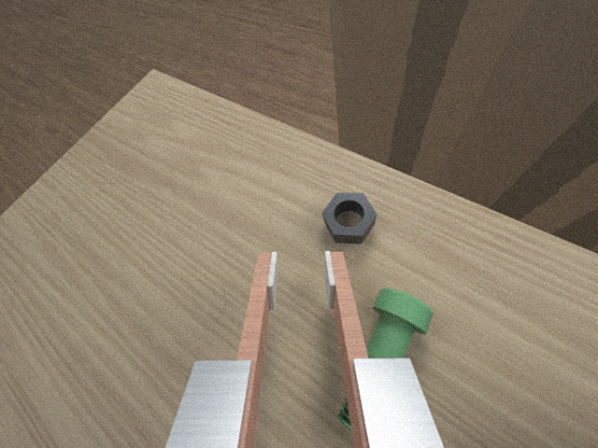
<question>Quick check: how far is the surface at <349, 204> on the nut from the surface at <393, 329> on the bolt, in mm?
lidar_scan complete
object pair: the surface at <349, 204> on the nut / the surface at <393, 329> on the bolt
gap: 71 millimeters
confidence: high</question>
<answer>71mm</answer>
